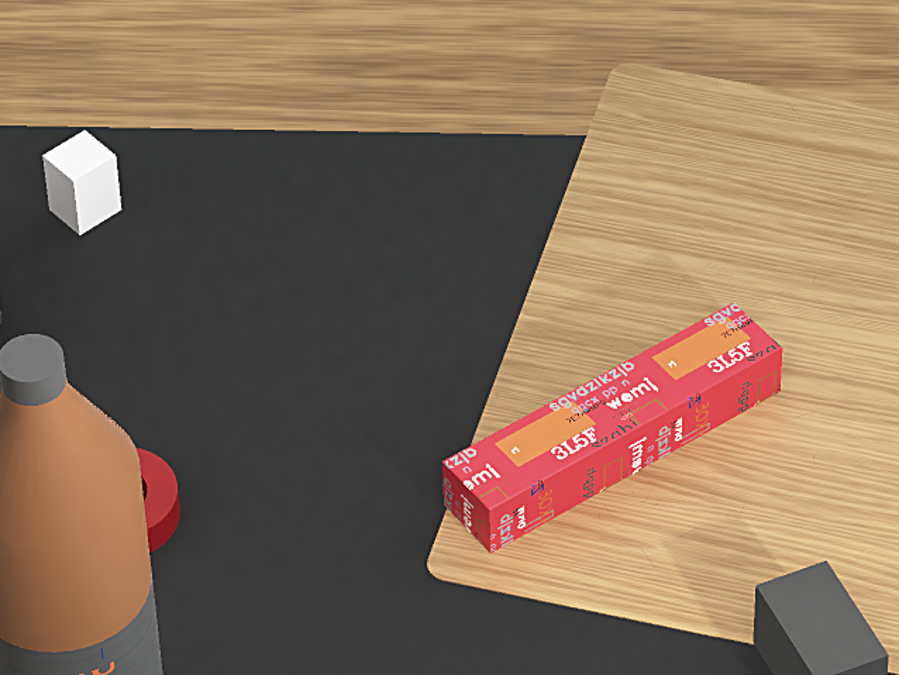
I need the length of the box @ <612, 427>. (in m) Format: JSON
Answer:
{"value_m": 0.2}
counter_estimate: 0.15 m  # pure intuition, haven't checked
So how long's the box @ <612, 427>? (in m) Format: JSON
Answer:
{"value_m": 0.2}
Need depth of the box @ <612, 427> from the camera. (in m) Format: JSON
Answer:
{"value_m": 2.24}
